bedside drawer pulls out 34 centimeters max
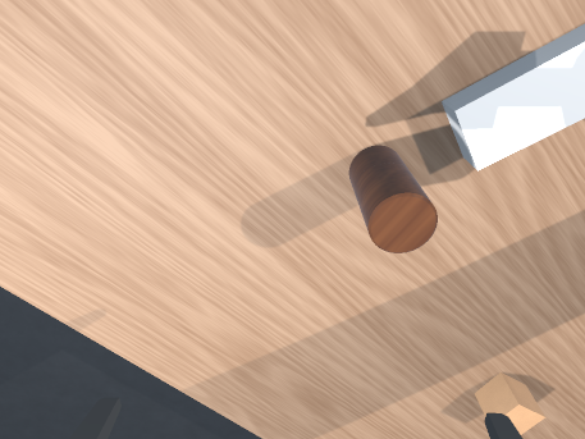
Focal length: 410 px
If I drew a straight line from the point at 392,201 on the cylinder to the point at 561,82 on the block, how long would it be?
11.7 centimeters
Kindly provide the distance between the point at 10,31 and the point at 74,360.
134.2 centimeters
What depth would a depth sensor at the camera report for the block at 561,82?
21.8 centimeters
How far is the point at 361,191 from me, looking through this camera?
22.5 centimeters
